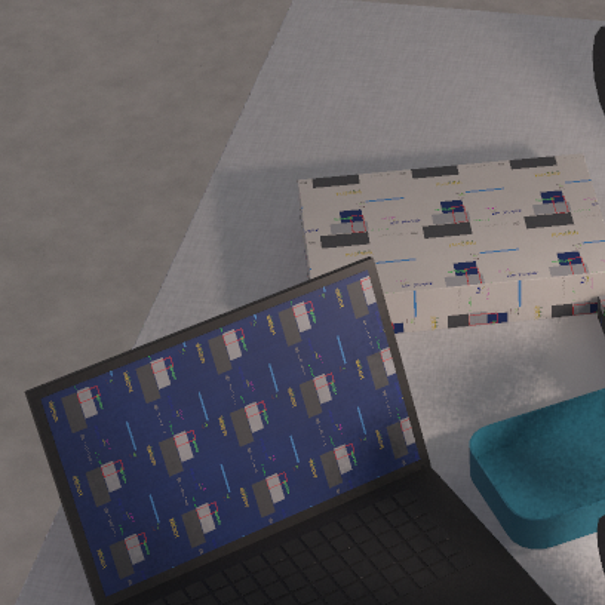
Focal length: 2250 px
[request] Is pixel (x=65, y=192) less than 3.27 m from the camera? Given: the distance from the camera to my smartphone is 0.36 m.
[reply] No
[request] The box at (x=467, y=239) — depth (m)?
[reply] That's 2.24 m.
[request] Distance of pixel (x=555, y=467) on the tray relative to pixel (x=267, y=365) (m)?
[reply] Around 0.29 m, point to point.
